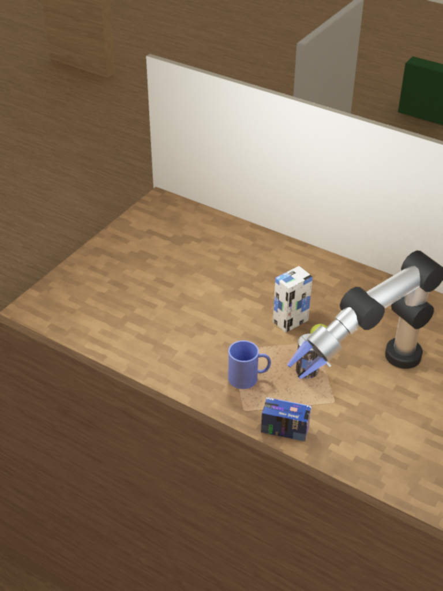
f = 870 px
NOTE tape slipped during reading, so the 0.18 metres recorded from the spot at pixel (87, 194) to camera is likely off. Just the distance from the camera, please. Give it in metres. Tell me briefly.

Looks like 4.4 metres.

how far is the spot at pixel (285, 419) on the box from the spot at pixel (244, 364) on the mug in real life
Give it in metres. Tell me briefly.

About 0.21 metres.

